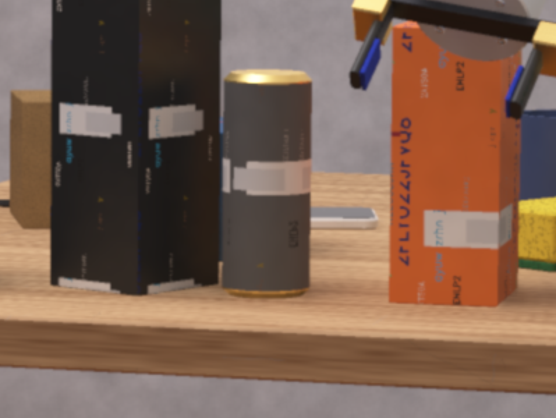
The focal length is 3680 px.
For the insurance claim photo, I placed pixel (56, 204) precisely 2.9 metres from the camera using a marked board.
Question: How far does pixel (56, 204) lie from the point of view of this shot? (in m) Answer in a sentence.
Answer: The z-distance from the camera to pixel (56, 204) is 2.9 metres.

